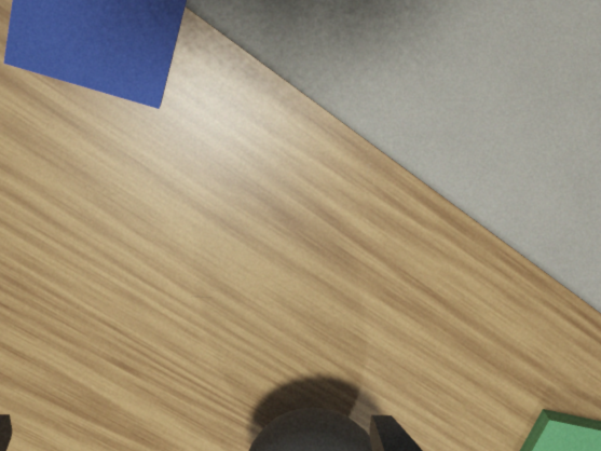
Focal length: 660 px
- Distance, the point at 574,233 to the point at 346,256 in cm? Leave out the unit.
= 10.1
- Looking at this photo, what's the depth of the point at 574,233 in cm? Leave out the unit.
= 29.8
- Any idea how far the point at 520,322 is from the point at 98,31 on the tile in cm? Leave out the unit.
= 22.5
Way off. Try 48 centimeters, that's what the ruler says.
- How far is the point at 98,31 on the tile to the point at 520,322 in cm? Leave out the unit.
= 48
